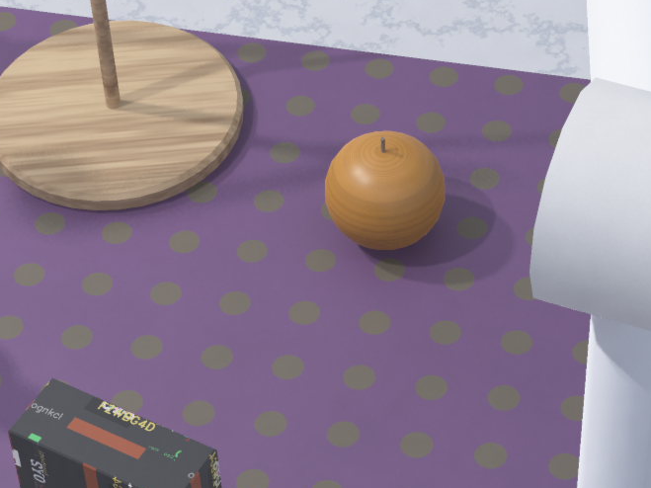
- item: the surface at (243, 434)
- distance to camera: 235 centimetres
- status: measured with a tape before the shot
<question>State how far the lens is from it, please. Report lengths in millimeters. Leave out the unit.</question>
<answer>2350</answer>
